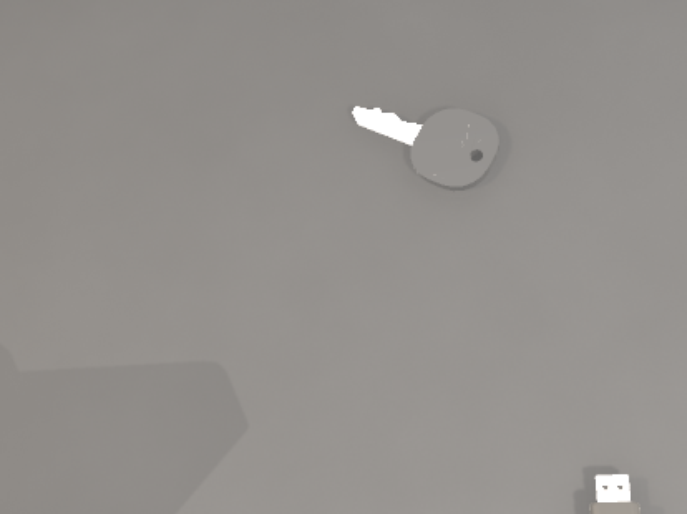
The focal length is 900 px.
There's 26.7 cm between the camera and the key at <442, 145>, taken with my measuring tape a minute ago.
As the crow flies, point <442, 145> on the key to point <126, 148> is 10.6 cm.
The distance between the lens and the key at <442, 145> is 26.7 cm.
